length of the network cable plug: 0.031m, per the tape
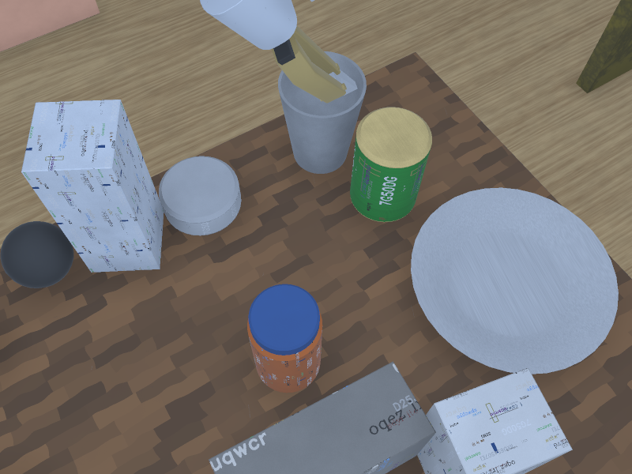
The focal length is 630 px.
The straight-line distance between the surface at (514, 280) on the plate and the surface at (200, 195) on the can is 0.339m.
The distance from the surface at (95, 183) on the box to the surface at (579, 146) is 1.325m.
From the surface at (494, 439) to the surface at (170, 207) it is 0.386m.
